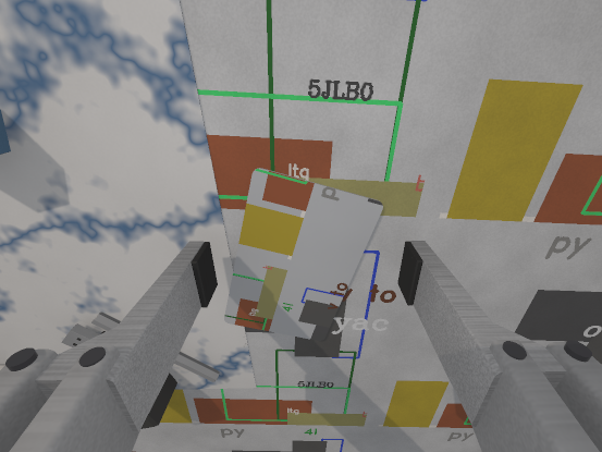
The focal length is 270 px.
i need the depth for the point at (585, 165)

0.096 m.

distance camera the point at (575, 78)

0.083 m.

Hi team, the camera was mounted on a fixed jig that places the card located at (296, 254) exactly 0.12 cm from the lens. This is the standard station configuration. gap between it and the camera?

Roughly 0.121 m. The 0.12 cm figure must have the wrong number or unit.

